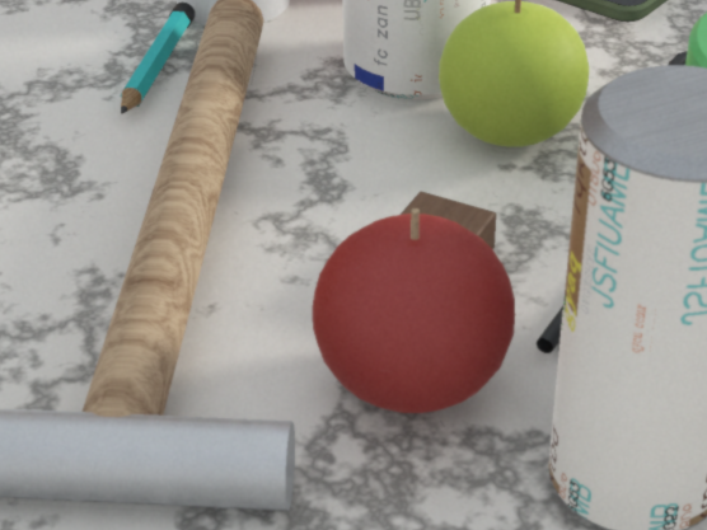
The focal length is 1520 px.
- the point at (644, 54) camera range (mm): 683
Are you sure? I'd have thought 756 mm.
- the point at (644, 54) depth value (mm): 683
